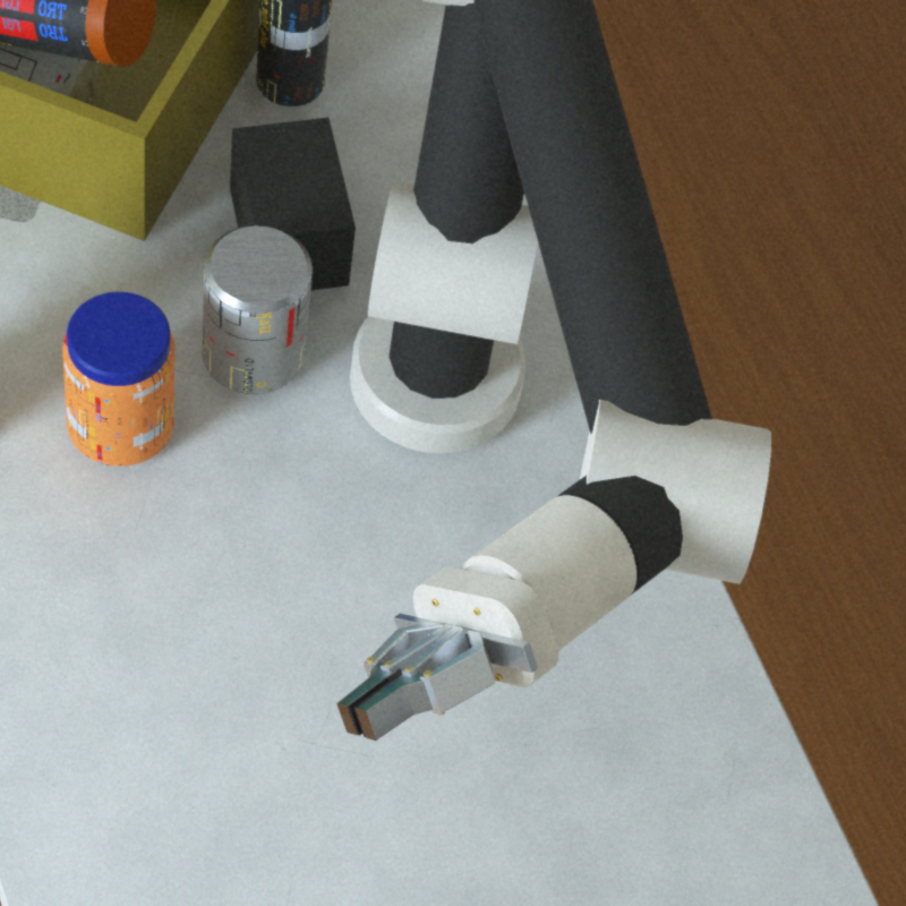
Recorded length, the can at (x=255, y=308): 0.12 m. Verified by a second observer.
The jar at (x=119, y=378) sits 1.67 m from the camera.
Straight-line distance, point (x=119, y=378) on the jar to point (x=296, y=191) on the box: 0.22 m.
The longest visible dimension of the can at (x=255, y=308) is 0.12 m.
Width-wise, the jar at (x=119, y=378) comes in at 0.07 m.
